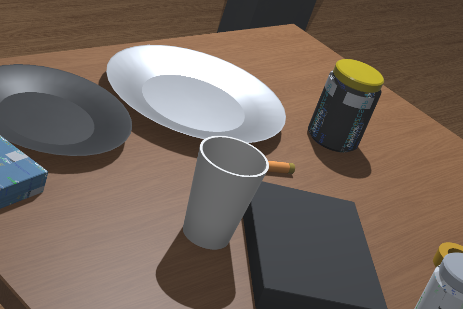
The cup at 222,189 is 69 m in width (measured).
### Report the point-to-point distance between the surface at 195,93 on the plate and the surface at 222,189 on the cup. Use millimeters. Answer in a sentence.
I'd say 384 mm.

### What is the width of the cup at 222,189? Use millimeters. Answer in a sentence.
That 69 m doesn't fit this picture. I'd estimate 69 mm.

